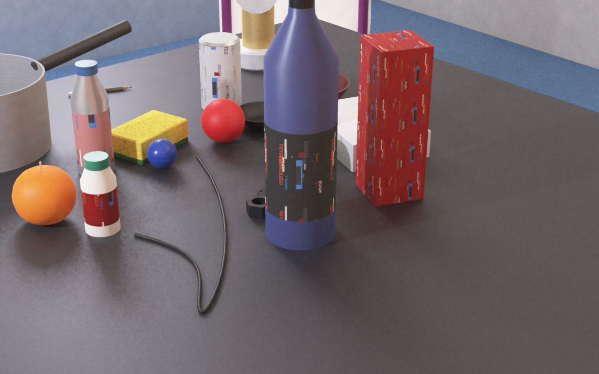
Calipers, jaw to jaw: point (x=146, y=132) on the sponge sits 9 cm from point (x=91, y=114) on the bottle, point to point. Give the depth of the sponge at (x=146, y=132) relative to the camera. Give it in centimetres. 110.4
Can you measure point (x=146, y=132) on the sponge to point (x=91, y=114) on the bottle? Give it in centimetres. 9
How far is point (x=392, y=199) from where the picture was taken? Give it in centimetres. 100.8
